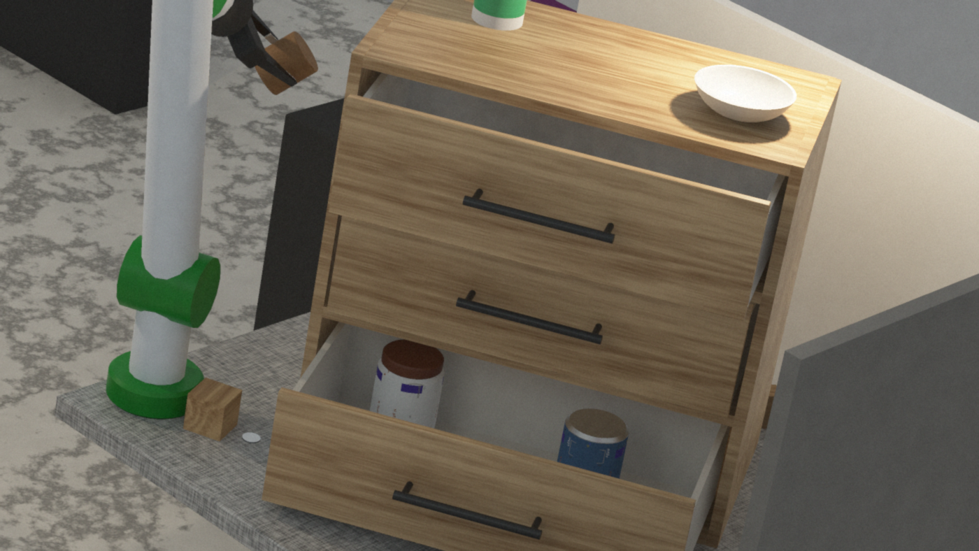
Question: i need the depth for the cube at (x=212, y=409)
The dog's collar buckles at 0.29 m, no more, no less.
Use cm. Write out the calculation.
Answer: Physical span ≈ 6.5 cm
Endpoints: (187, 400), (238, 418)
Span in pixels = √((238 − 187)² + (418 − 400)²) = 54 px
Focal length ≈ 3340 px
Depth = focal length × physical span / span in pixels = 3340 × 6.5 / 54 = 402.0 cm
